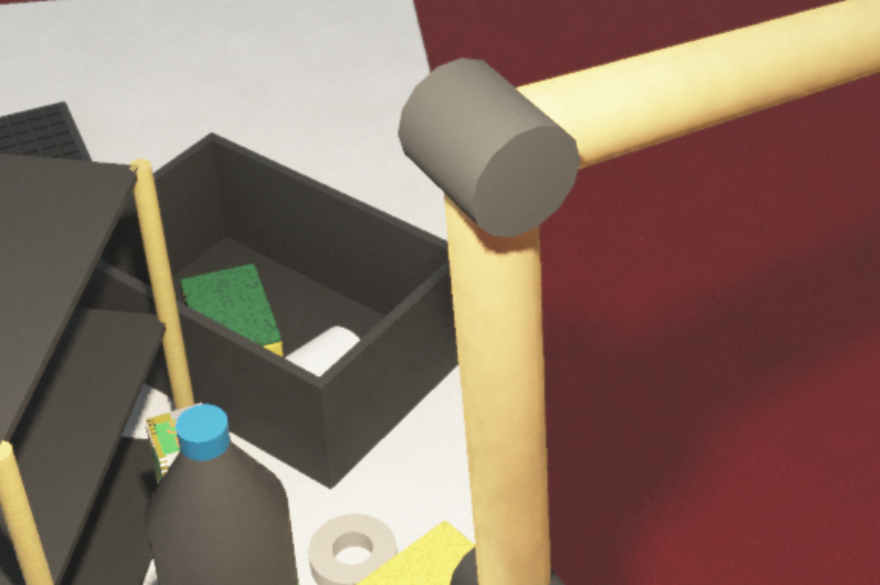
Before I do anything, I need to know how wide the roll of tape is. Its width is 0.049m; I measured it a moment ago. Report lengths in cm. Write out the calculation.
Physical size ≈ 4.9 cm (as stated)
No estimate is needed, so the answer is 4.9 cm.
